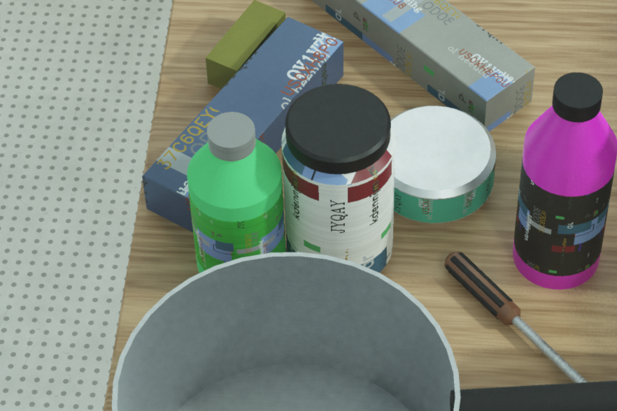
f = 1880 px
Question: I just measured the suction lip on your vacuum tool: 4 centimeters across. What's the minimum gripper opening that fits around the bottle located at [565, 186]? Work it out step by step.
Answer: Depth ≈ 119.4 cm
Edge pixels: (521, 173), (610, 187)
Apparent span = √((610 − 521)² + (187 − 173)²) = 90 px
Actual span = depth × apparent span ÷ focal length = 119.4 × 90 ÷ 1880 = 5.7 cm
